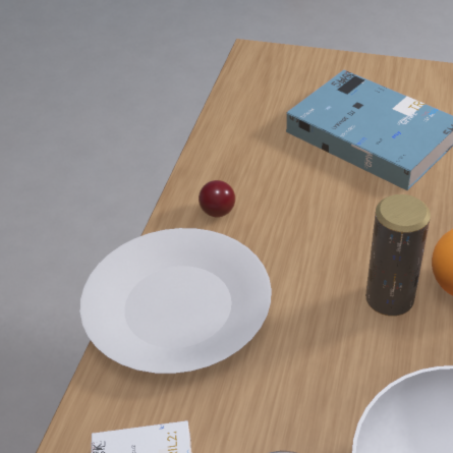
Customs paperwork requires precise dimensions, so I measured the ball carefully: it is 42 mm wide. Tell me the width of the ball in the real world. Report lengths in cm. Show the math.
Physical size ≈ 4.2 cm (given)
There's nothing to calculate: the width is 4.2 cm.
